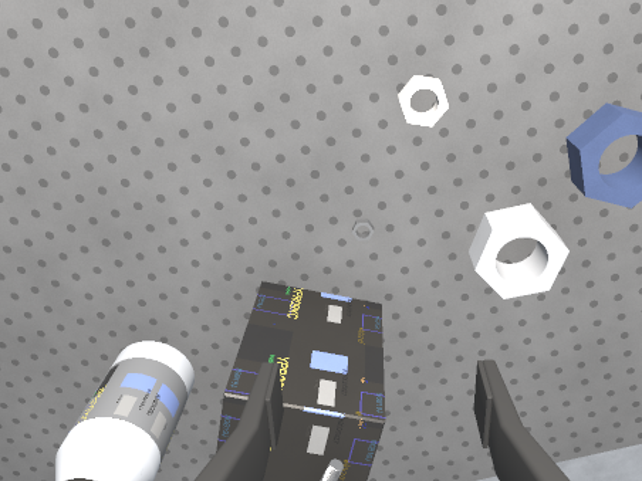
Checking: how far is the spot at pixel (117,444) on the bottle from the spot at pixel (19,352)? about 4.5 inches
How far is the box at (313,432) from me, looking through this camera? about 9.1 inches
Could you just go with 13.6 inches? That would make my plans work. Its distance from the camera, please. about 9.1 inches
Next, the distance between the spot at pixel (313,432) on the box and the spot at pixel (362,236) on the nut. about 3.9 inches
